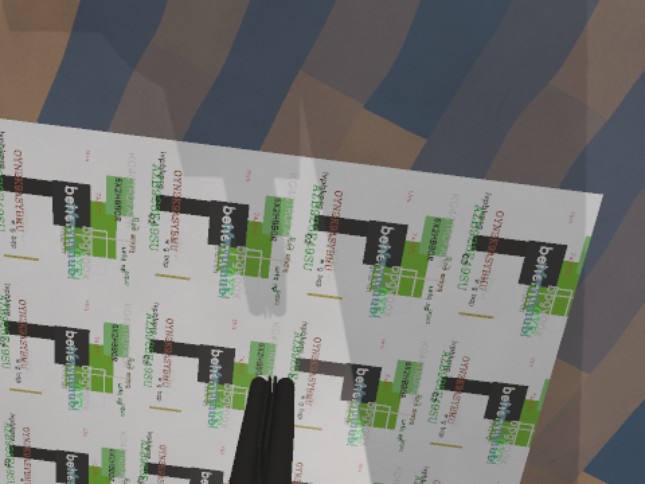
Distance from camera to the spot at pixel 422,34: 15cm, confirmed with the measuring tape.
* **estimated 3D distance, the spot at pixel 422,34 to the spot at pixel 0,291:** 16.3cm
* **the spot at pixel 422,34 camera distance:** 15cm
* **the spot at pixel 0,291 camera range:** 17cm
